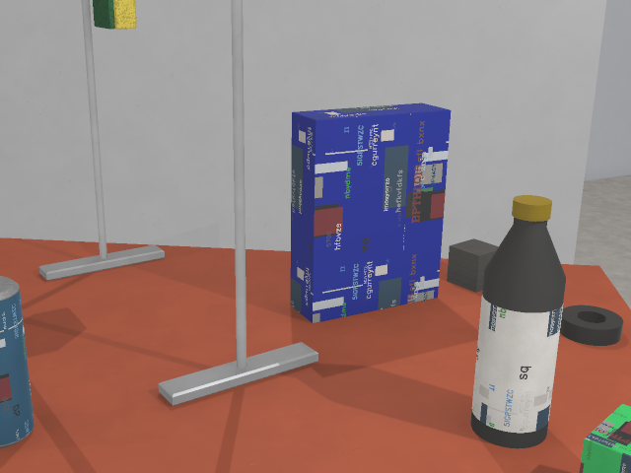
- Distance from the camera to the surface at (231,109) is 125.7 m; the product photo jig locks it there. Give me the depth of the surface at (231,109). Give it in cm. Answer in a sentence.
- Roughly 125.7 centimeters. The 125.7 m figure must have the wrong number or unit.
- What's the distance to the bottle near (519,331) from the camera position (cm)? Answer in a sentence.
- I'd say 63 centimeters.
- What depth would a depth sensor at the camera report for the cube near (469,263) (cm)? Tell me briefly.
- Around 98.6 centimeters.
